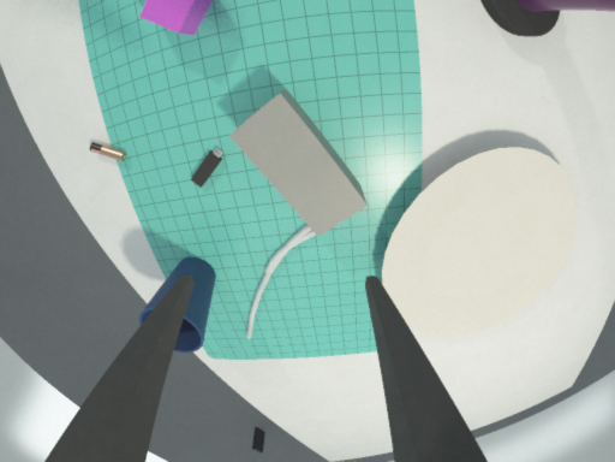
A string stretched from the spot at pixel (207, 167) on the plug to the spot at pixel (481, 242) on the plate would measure 30.7 centimeters.
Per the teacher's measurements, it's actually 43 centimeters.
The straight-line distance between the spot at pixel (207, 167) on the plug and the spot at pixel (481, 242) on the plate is 43 centimeters.
